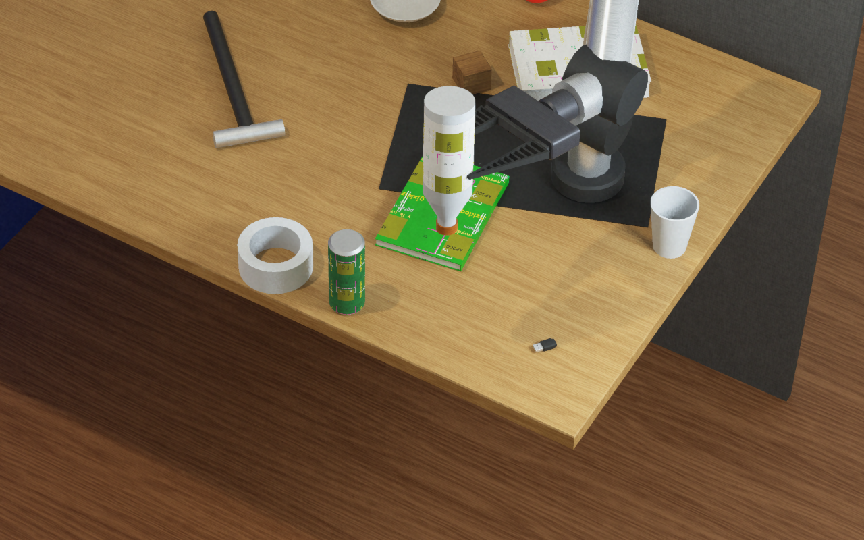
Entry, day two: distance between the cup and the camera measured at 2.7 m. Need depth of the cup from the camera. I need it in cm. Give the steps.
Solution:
Distance from the camera ≈ 270.0 cm (your figure)
Answer: 270.0 cm
